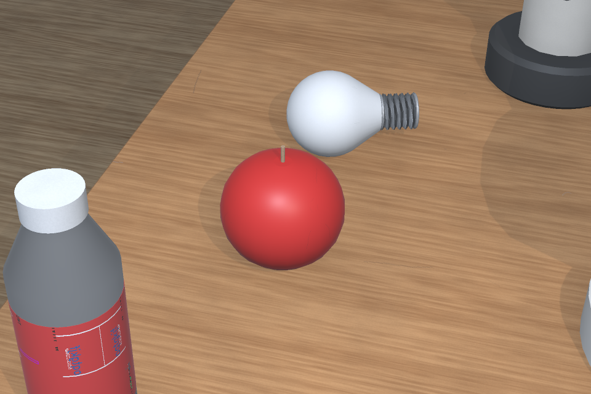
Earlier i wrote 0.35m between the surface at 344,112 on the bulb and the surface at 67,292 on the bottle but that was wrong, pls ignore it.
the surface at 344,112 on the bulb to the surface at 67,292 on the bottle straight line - 0.282m
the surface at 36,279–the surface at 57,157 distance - 1.689m
